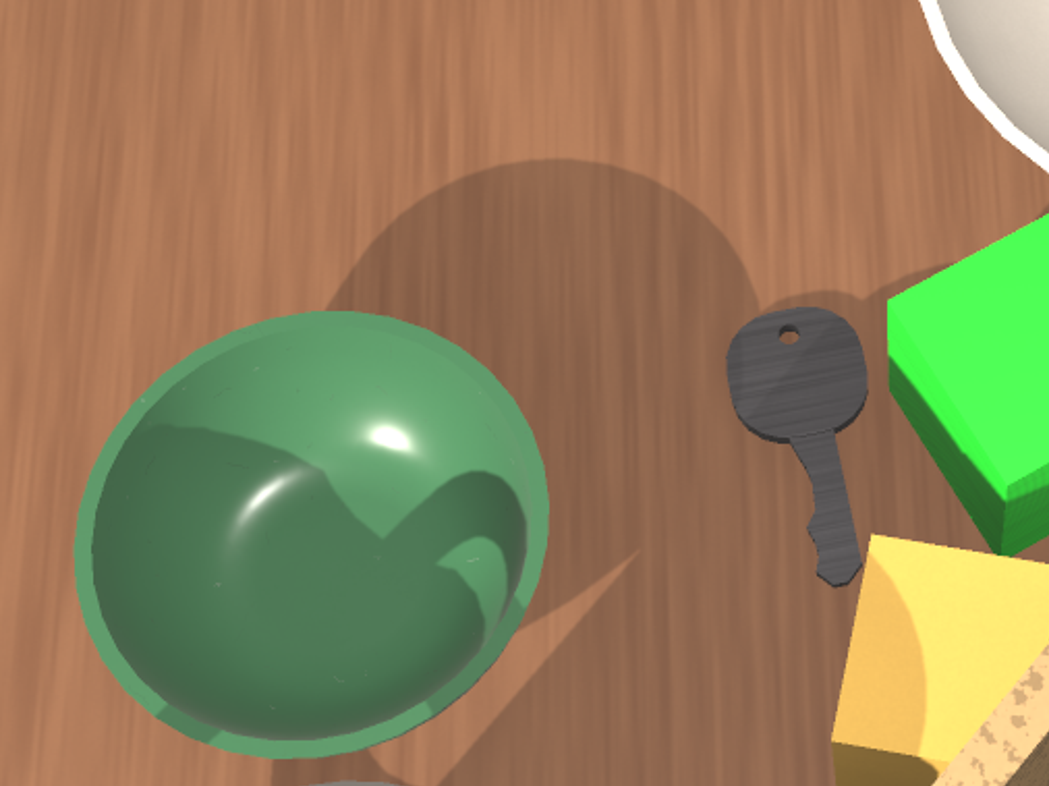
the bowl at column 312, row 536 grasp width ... 8 centimetres.
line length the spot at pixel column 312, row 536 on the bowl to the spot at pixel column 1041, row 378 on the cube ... 13.6 centimetres.
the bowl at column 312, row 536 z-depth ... 46.1 centimetres.
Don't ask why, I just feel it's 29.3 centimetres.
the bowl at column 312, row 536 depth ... 46.1 centimetres.
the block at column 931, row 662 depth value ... 41.4 centimetres.
